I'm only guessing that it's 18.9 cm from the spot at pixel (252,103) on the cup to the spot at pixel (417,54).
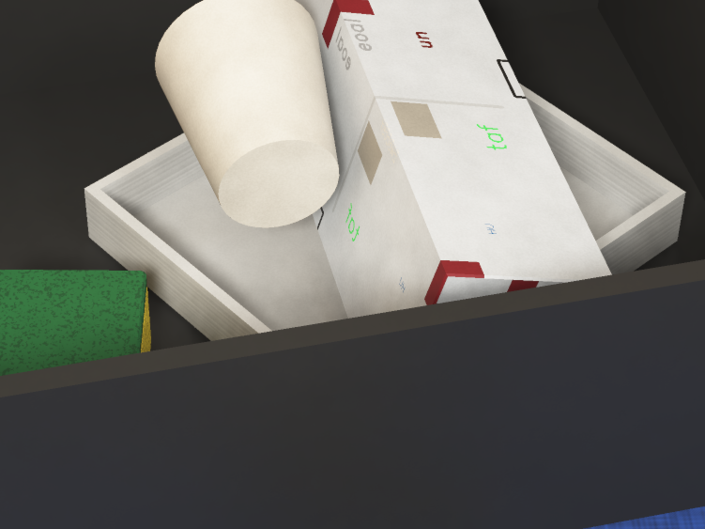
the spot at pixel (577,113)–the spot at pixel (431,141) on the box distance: 16.3 cm
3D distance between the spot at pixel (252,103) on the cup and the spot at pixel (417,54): 7.6 cm
